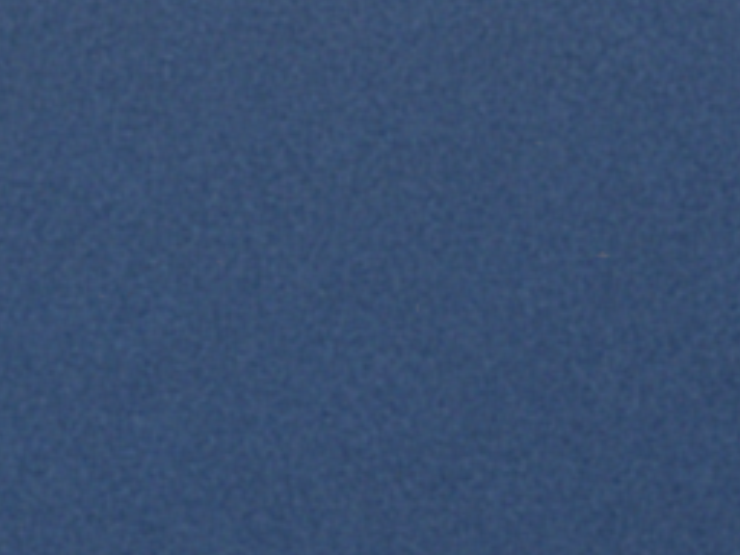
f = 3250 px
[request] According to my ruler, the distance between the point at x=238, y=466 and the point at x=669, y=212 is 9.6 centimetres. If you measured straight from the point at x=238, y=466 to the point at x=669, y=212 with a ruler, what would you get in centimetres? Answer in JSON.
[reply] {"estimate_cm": 9.6}
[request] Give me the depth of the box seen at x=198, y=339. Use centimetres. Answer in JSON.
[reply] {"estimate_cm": 46.9}
